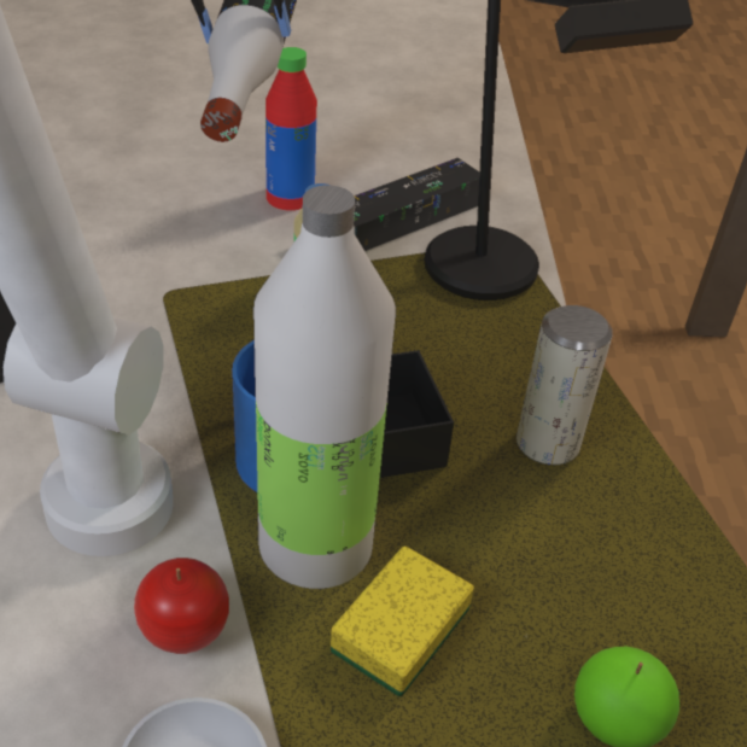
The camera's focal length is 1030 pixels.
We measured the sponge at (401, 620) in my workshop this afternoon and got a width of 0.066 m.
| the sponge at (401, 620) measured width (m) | 0.066 |
